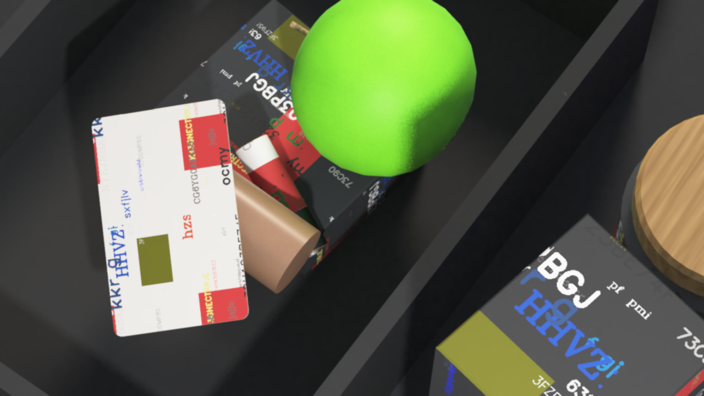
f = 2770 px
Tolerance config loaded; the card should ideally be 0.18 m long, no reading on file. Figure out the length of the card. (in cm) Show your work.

Depth: about 107.2 cm
Opposite edges: (157, 109), (182, 327)
Span in the image = sqrt((182 - 157)^2 + (327 - 109)^2) = 219 px
Physical span = depth * span in the image / focal length = 107.2 * 219 / 2770 = 8.5 cm
